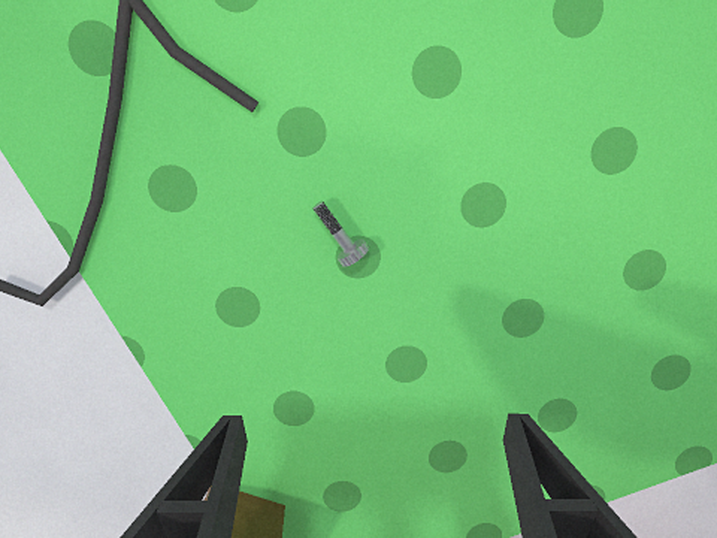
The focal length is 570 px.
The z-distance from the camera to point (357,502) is 20 centimeters.
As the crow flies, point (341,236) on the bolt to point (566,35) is 8 centimeters.
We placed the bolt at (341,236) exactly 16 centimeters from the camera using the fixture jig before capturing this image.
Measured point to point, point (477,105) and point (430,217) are 3 centimeters apart.
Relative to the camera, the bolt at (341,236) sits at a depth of 16 centimeters.
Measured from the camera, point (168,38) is 14 centimeters away.
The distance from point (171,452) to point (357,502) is 7 centimeters.
